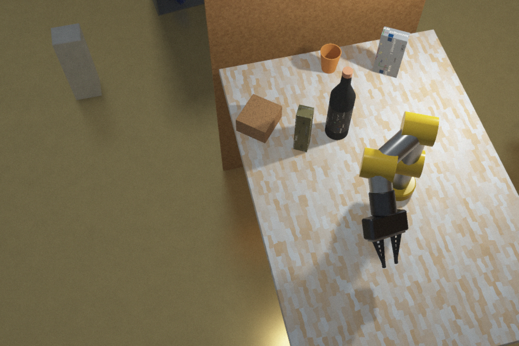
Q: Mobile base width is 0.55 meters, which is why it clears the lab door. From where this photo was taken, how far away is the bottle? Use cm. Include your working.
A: Physical size ≈ 7.4 cm
Edge pixels: (329, 101), (353, 105)
Apparent size = √((353 - 329)² + (105 - 101)²) = 24 px
Focal length ≈ 600 px
Depth = focal length · physical size / apparent size = 600 · 7.4 / 24 = 185.0 cm
